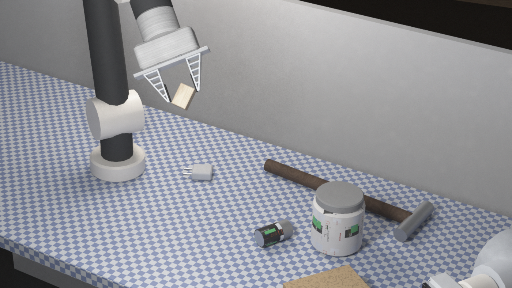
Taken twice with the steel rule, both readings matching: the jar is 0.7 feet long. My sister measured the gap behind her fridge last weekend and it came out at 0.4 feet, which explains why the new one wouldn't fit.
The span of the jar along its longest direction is 0.7 feet.
